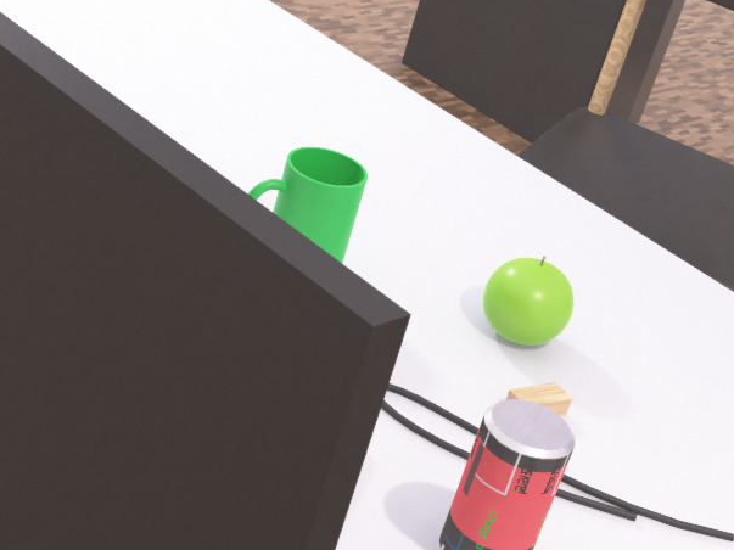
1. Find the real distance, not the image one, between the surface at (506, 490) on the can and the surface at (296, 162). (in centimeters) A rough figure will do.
Around 44 centimetres
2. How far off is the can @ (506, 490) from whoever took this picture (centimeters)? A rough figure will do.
Around 111 centimetres
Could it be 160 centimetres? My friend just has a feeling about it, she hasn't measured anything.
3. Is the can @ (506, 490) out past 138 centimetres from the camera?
No
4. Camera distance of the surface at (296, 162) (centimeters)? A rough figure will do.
Around 144 centimetres
